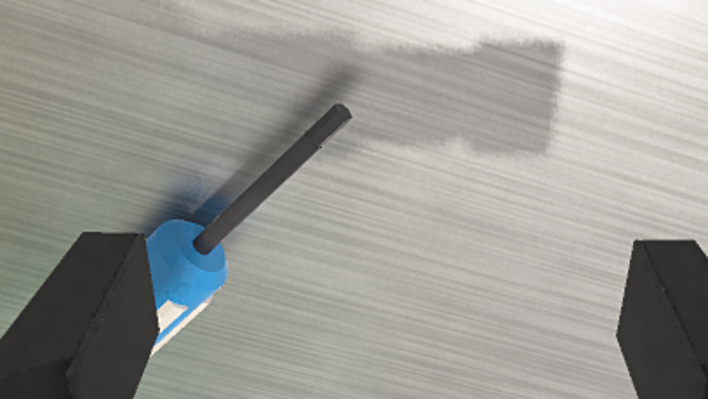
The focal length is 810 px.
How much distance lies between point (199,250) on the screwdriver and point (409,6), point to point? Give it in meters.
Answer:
0.075
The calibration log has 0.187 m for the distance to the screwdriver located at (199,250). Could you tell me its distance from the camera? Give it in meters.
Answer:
0.187
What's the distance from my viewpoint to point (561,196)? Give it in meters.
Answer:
0.189
